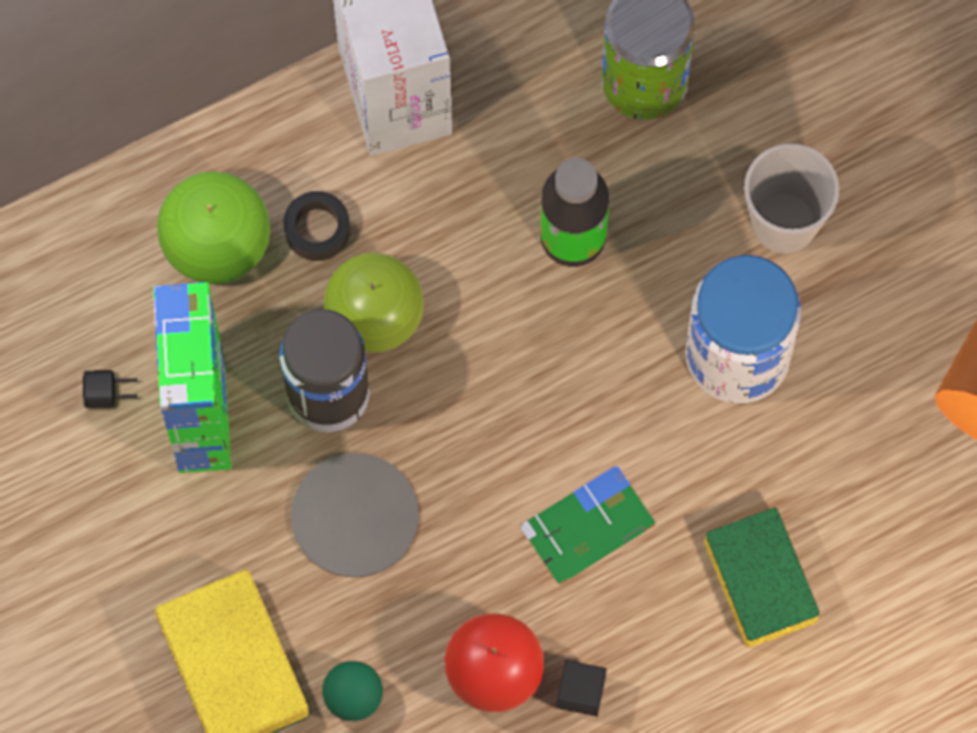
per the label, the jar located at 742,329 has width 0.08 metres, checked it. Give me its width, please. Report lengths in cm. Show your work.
True span ≈ 8.0 cm, as given
No estimate is needed, so the answer is 8.0 cm.
